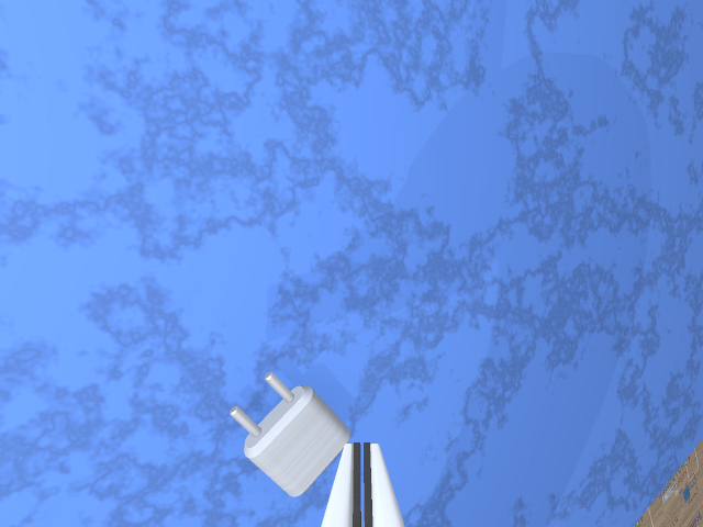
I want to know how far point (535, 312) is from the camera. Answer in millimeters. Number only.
274
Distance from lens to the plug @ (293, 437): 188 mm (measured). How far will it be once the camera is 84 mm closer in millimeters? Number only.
104
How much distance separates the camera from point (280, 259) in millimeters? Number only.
194
